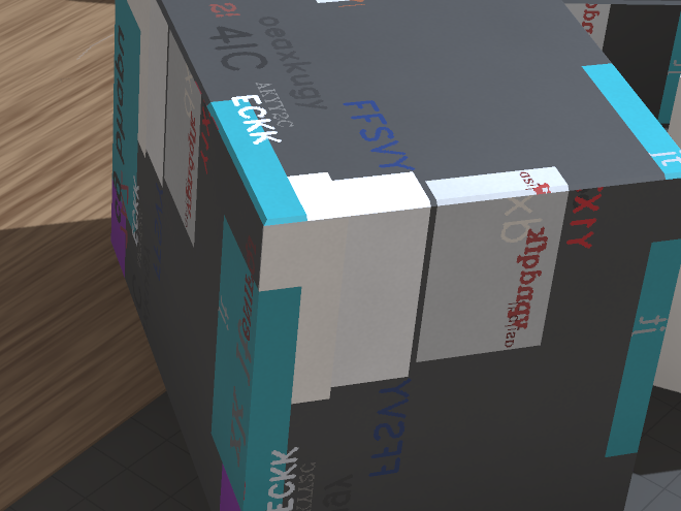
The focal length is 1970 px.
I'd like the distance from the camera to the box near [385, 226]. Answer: about 35.5 centimeters
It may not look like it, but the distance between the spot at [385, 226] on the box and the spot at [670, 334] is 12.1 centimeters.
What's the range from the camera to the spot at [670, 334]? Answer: about 45.2 centimeters
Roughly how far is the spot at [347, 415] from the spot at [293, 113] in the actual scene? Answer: about 5.9 centimeters
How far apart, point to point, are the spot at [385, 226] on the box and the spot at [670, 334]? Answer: 12.1 centimeters
